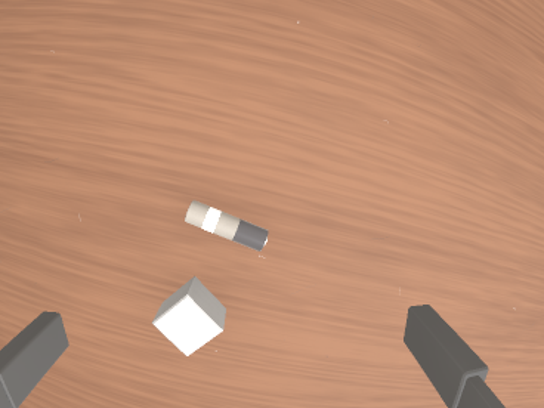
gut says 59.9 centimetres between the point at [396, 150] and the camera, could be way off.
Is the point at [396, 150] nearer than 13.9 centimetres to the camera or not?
No.
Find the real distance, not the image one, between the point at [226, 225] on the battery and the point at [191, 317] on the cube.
Just about 5.9 centimetres.
